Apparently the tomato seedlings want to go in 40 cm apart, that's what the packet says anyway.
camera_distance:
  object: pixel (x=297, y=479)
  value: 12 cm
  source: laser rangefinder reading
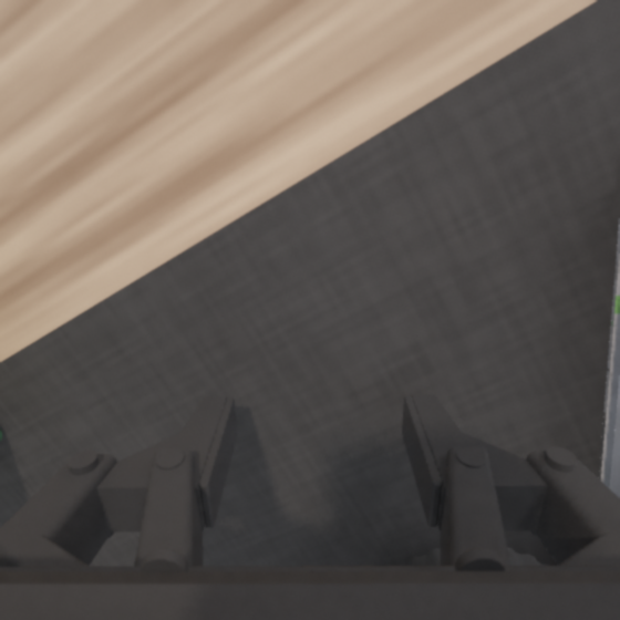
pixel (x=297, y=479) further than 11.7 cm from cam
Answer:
yes
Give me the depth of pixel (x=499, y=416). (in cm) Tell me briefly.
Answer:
The range from the camera to pixel (x=499, y=416) is 10.7 cm.
